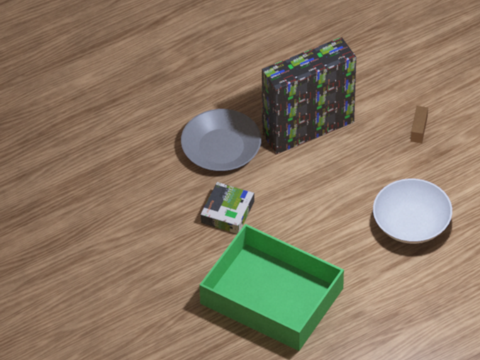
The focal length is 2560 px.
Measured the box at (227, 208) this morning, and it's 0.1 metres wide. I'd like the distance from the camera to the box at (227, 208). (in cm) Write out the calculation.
Actual size = 10.0 cm, as given
Opposite edges: (207, 201), (248, 214)
Apparent size = √((248 − 207)² + (214 − 201)²) = 43 px
Distance from the camera = focal length × actual size / apparent size = 2560 × 10.0 / 43 = 595.3 cm
